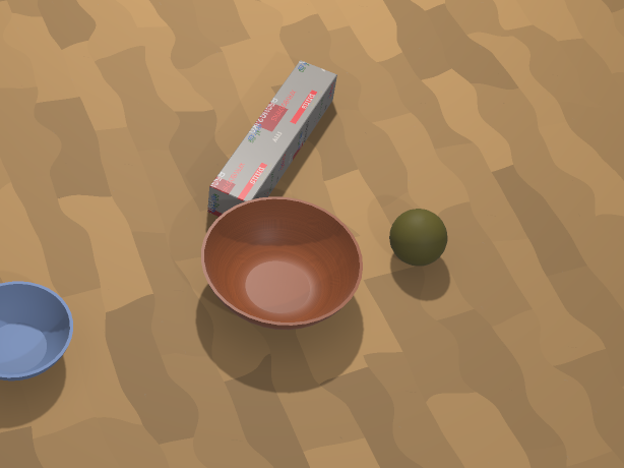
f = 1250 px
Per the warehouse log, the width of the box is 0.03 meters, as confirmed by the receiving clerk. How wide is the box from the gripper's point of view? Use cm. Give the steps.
Real span ≈ 3.0 cm (given)
So the width is 3.0 cm.
